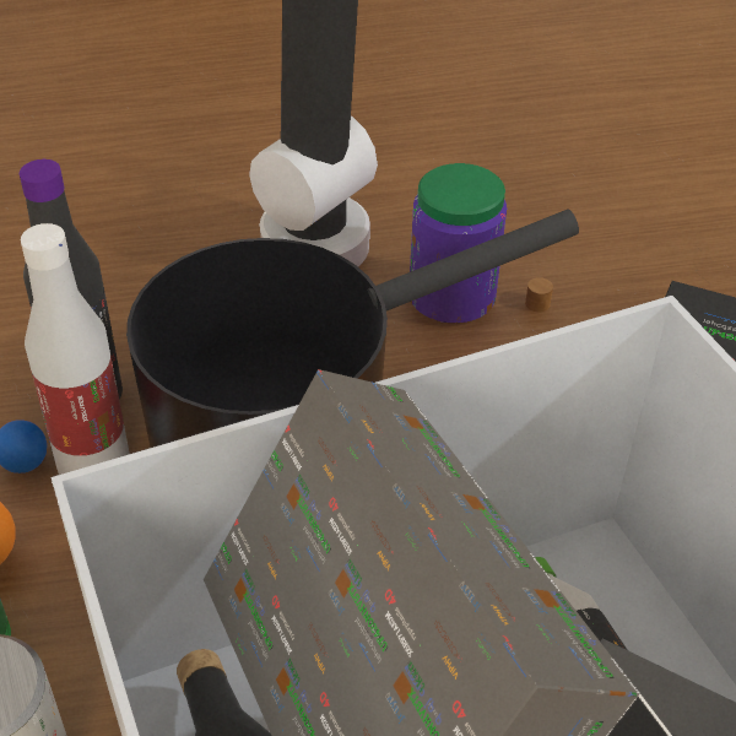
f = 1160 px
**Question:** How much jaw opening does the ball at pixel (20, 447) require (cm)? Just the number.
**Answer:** 4.1

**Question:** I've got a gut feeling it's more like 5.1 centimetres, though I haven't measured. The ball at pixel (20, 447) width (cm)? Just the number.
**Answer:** 4.1

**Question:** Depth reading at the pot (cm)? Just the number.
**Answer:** 102

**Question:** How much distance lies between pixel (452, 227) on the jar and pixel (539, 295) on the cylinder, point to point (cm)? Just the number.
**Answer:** 12.4

